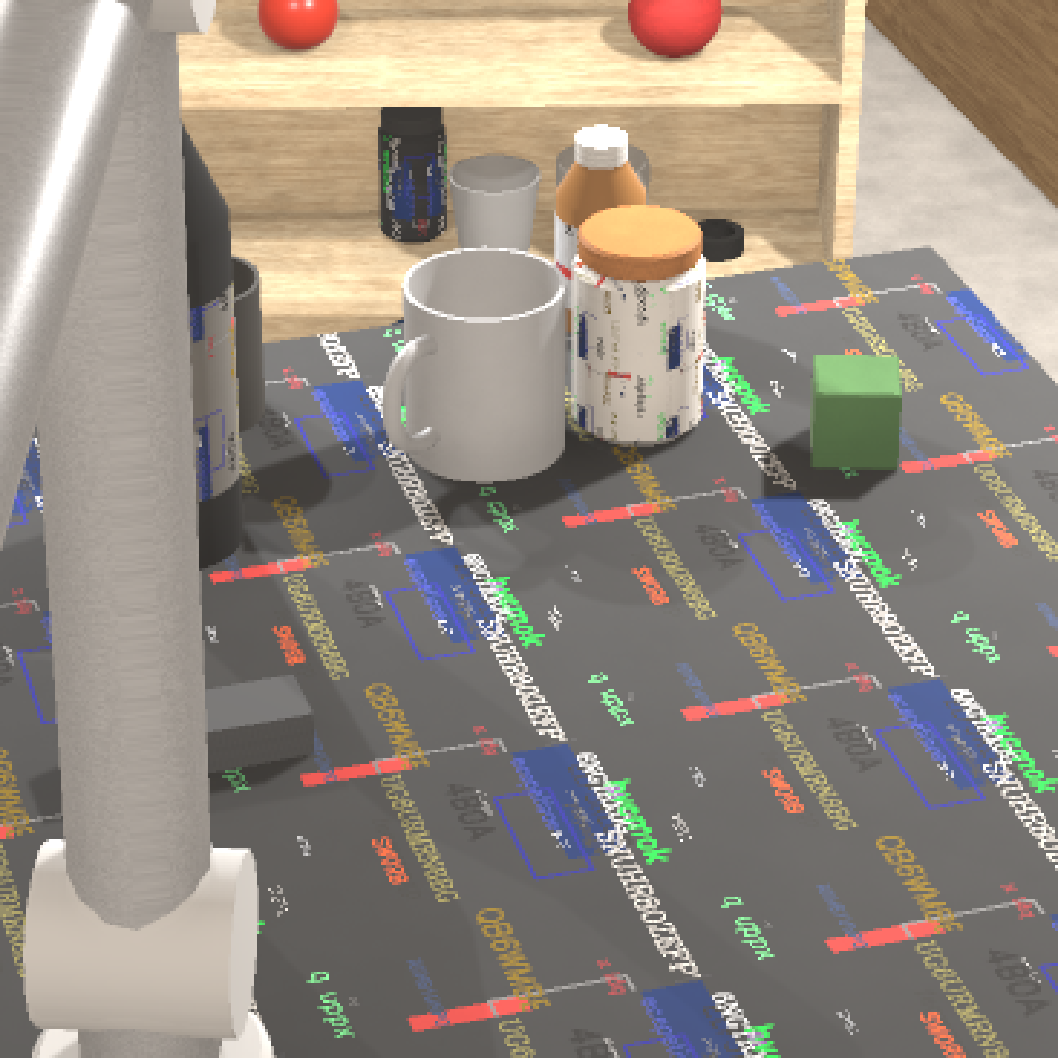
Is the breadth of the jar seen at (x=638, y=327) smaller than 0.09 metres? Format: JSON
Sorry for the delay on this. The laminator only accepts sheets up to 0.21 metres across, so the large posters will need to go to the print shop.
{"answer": true}
